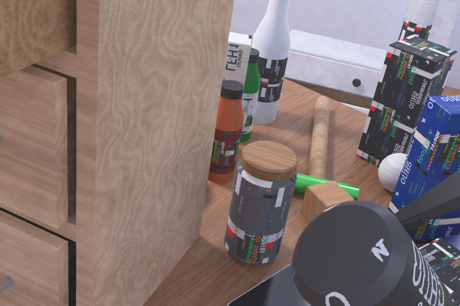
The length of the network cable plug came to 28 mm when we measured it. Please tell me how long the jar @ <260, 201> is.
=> 138 mm
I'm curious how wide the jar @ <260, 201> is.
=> 62 mm
